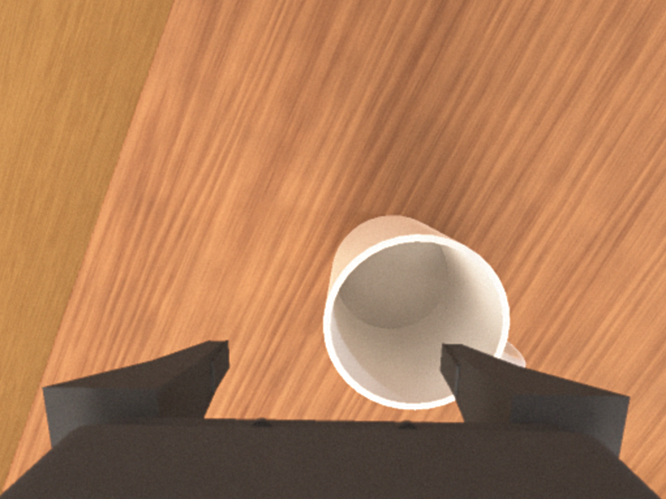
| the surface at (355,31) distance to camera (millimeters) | 277 |
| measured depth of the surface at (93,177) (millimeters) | 766 |
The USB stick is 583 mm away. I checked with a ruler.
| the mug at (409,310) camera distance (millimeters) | 302 |
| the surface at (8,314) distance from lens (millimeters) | 700 |
